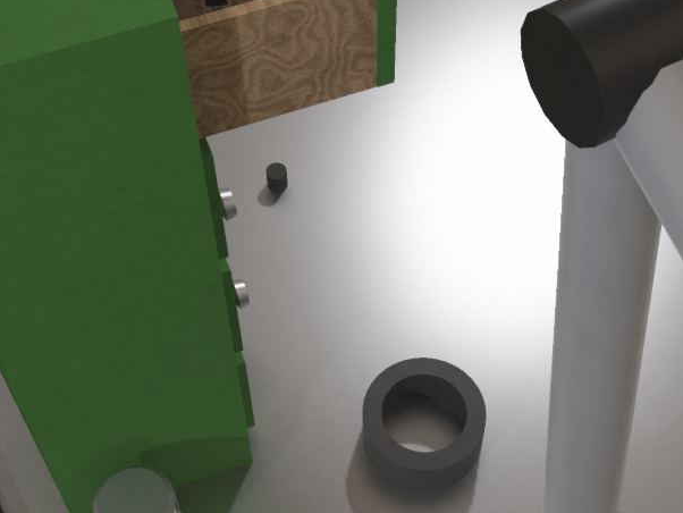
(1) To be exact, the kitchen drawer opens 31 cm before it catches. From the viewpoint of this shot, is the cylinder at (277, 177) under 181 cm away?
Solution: yes
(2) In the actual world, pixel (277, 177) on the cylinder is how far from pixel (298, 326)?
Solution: 16.2 cm
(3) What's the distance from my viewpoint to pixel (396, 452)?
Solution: 119.7 cm
